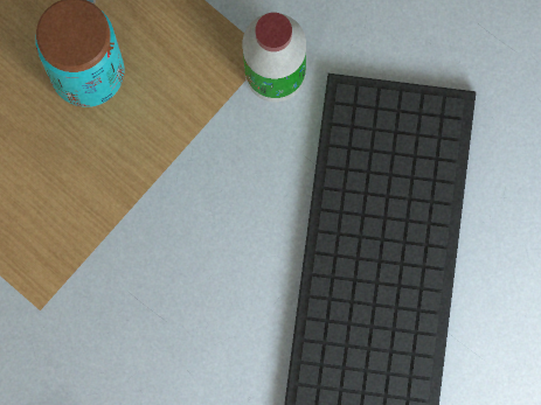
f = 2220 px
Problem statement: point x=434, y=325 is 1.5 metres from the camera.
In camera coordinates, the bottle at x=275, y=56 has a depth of 1.5 metres.
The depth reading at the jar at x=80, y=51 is 1.4 metres.
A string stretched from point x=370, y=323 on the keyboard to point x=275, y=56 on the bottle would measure 0.2 metres.
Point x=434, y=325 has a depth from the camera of 1.5 metres.
